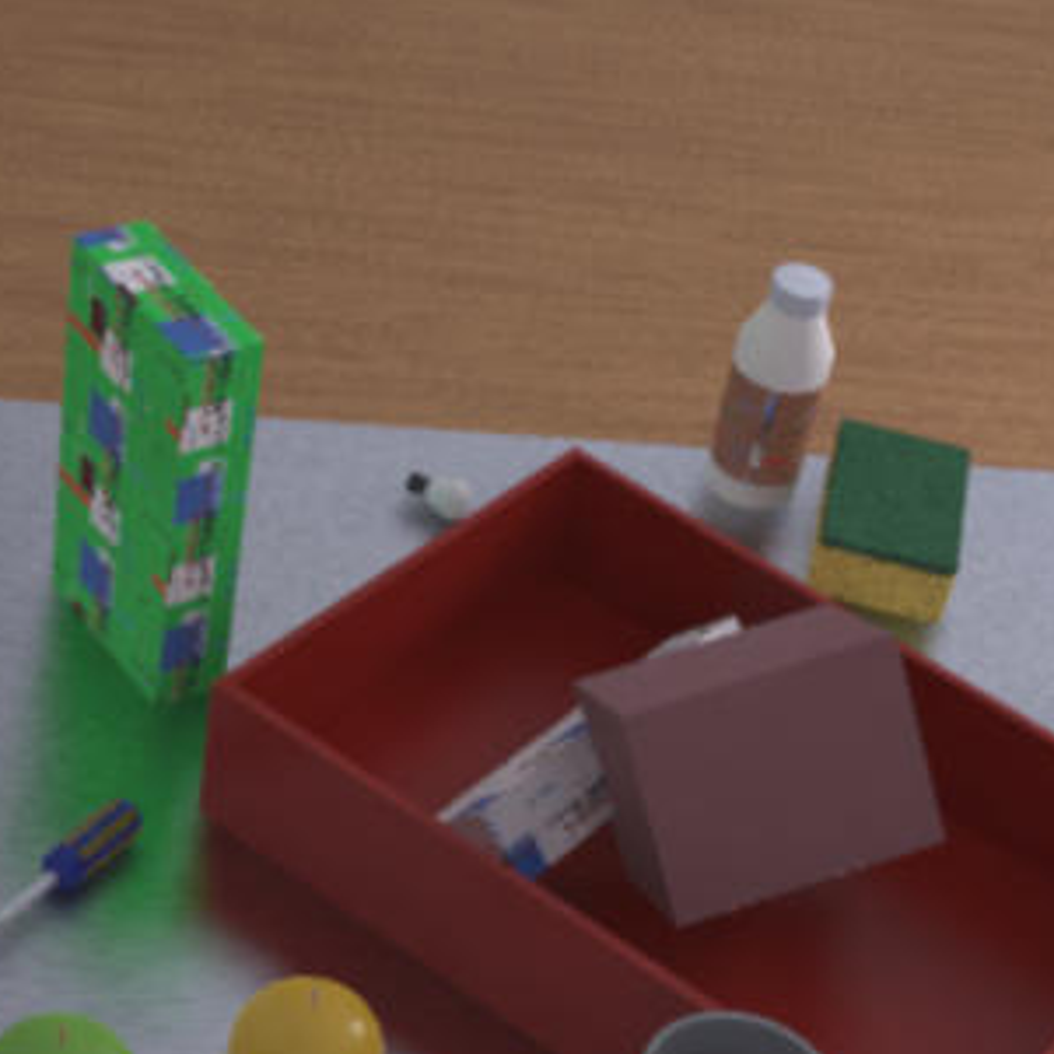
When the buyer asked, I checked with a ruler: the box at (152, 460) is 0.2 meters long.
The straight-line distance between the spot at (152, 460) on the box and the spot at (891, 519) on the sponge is 0.4 meters.
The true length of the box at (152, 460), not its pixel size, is 0.2 meters.
